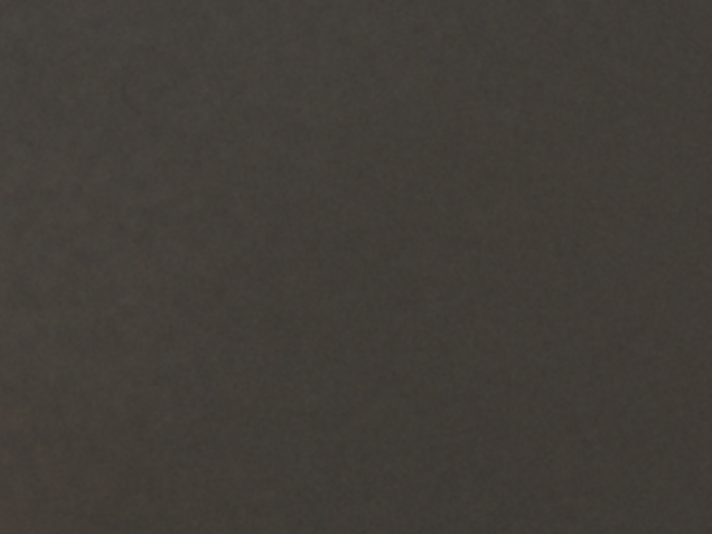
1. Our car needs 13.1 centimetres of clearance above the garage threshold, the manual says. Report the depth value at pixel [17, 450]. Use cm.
27.5 centimeters
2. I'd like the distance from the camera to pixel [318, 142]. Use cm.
20 centimeters
